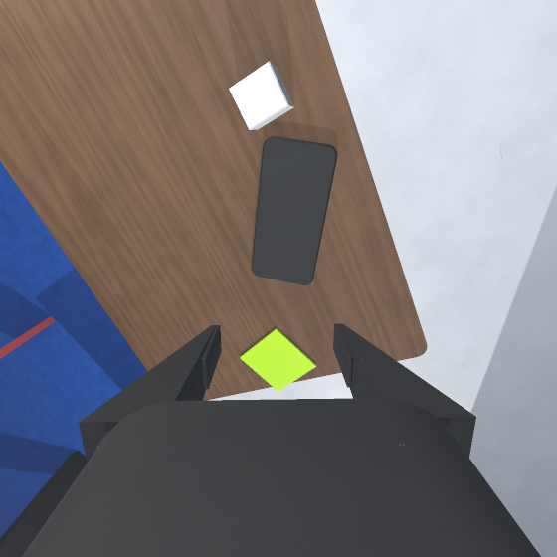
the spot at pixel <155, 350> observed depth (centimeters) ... 48.9
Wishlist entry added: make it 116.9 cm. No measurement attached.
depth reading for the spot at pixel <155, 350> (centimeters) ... 48.9
